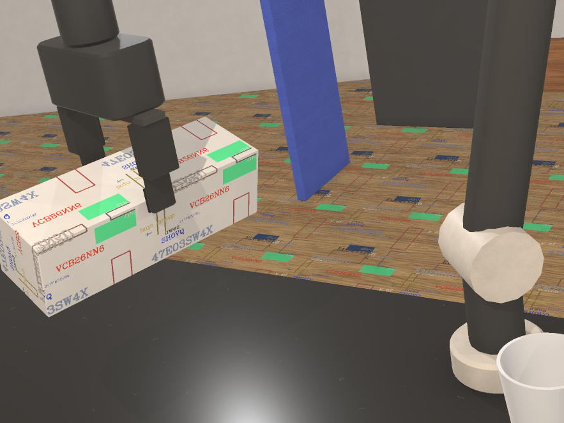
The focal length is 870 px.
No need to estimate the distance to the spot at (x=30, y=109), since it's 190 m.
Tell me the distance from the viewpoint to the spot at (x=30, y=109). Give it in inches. That 190 m doesn't fit this picture. I'd estimate 190.4 inches.
